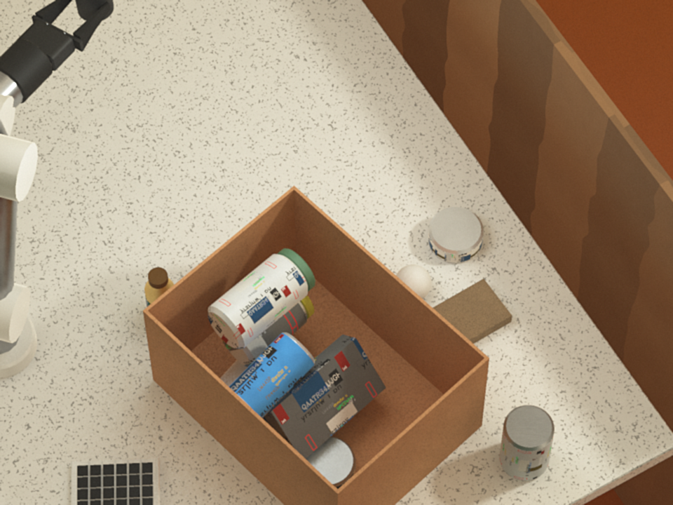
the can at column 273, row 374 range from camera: 3.52 m
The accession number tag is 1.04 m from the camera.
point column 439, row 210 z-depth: 3.85 m
